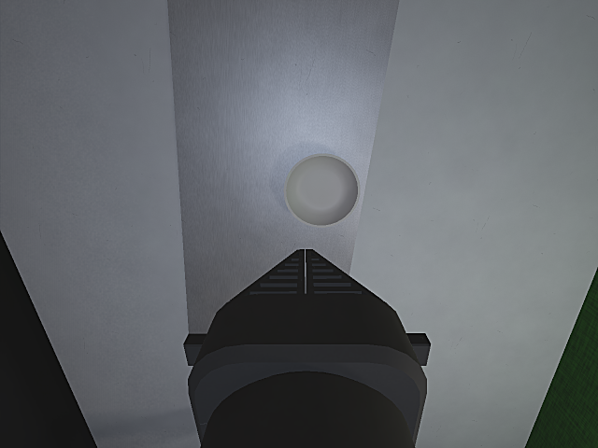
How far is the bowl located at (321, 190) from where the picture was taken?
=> 366 millimetres
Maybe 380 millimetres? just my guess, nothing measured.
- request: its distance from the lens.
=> 366 millimetres
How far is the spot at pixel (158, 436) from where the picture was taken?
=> 564 millimetres
